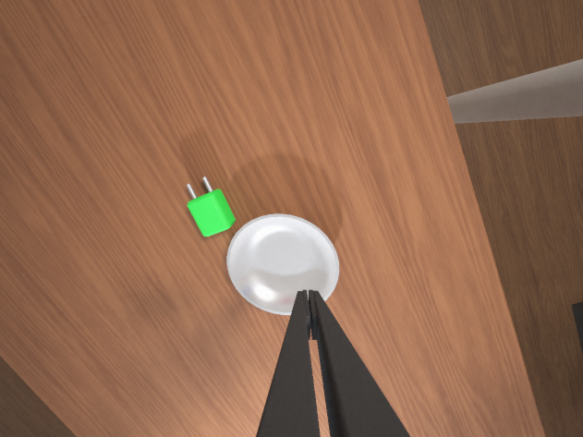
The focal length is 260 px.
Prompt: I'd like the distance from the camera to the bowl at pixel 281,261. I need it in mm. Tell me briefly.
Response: Maybe 276mm.

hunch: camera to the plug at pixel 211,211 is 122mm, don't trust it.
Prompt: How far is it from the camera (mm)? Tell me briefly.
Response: It's roughly 244mm from the lens.

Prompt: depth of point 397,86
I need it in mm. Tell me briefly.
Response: Roughly 213mm.

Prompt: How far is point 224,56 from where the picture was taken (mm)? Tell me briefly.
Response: Estimated at 222mm.

